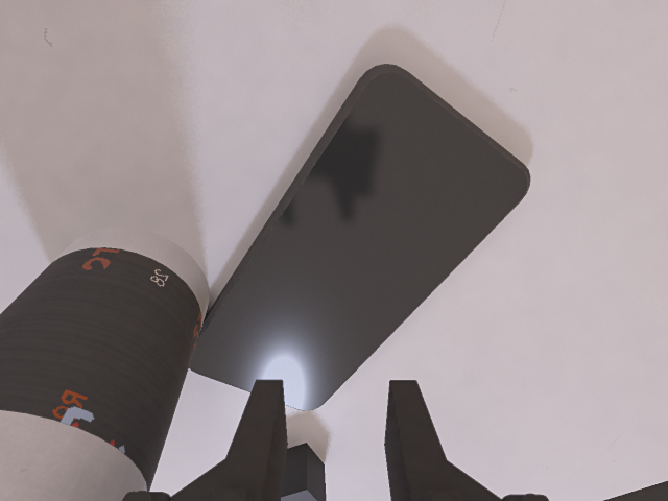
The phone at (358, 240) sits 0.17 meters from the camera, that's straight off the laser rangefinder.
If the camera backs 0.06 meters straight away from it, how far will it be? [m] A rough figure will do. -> 0.23 meters
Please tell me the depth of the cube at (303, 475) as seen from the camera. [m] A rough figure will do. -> 0.24 meters
